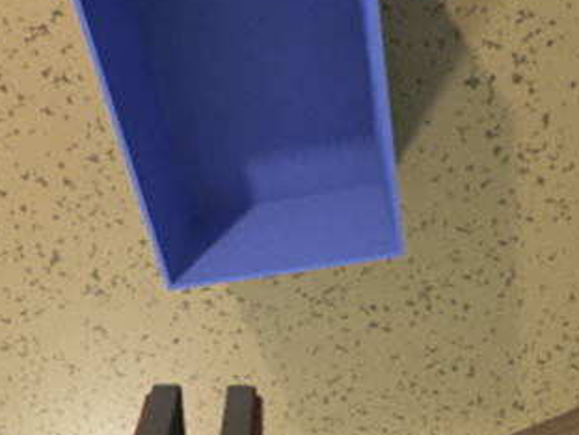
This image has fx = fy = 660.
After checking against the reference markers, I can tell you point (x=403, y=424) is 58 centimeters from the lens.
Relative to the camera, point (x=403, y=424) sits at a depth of 58 centimeters.
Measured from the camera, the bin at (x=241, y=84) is 44 centimeters away.
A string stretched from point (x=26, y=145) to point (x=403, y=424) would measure 39 centimeters.
